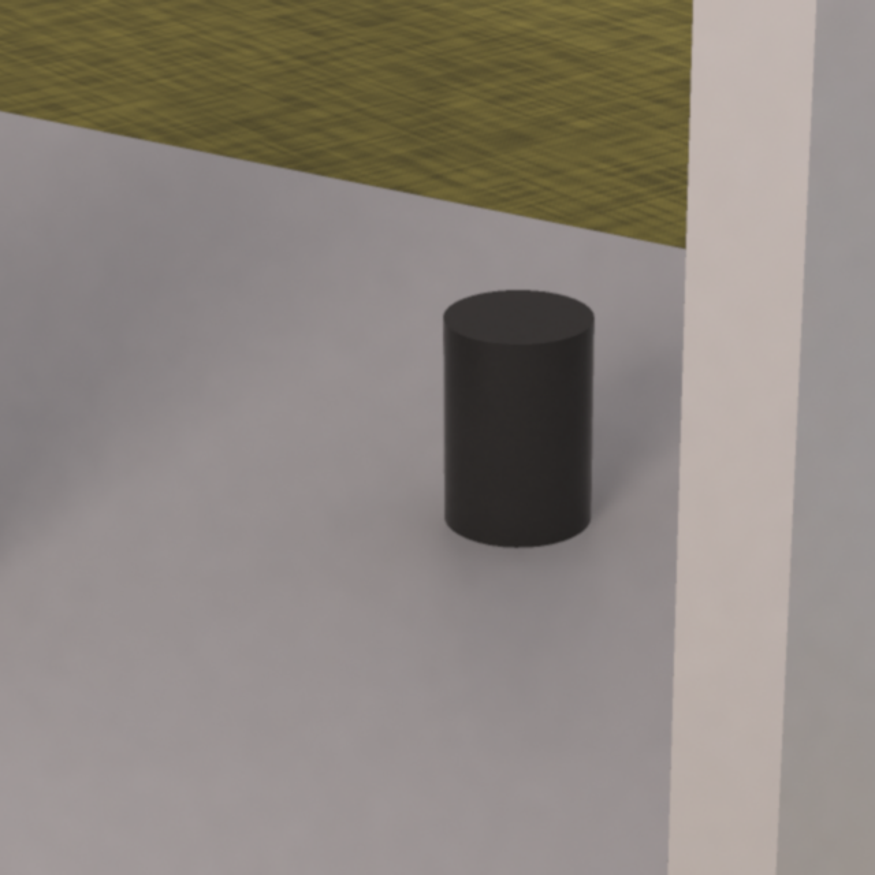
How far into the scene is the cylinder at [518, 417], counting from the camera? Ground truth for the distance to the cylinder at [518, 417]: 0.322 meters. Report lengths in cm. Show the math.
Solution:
Depth = 32.2 cm (from the question)
There's nothing to calculate: the depth is 32.2 cm.
